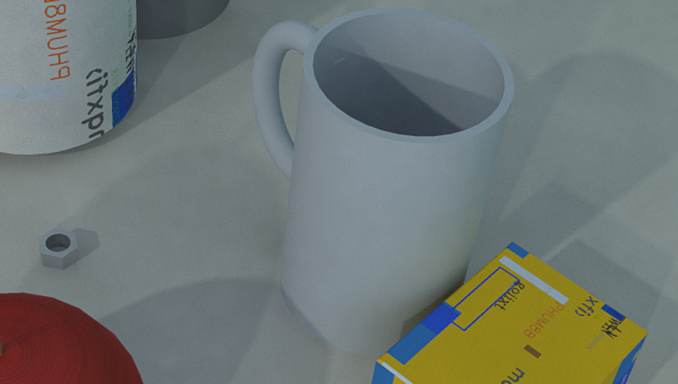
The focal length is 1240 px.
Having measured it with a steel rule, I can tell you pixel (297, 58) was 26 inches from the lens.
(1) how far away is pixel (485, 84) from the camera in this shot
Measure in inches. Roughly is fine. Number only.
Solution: 19
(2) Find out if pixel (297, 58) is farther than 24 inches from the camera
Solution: Yes
